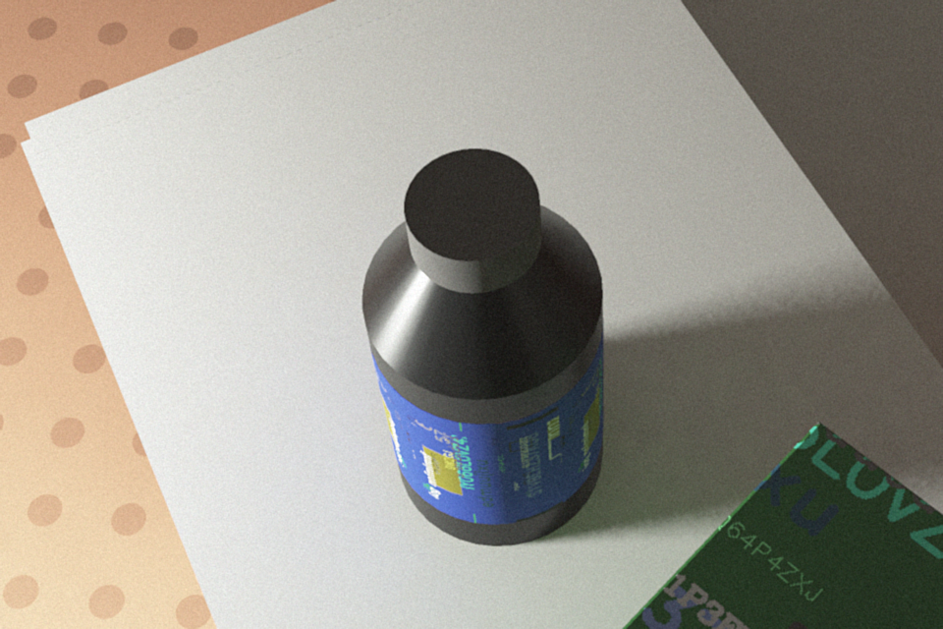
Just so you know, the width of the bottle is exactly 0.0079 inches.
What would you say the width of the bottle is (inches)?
Roughly 2.2 inches. The 0.0079 inches figure must have the wrong number or unit.
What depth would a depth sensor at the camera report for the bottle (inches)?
about 15 inches
